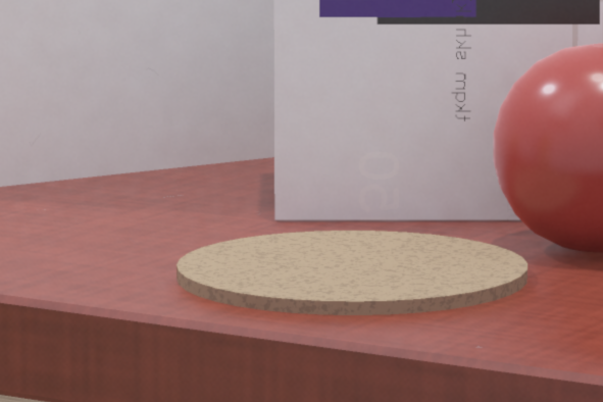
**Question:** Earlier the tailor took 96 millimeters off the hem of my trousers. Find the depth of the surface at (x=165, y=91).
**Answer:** approx. 1210 millimeters

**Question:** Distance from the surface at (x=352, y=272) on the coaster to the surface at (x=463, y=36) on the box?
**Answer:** approx. 118 millimeters

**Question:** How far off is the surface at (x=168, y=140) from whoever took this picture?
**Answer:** approx. 1214 millimeters

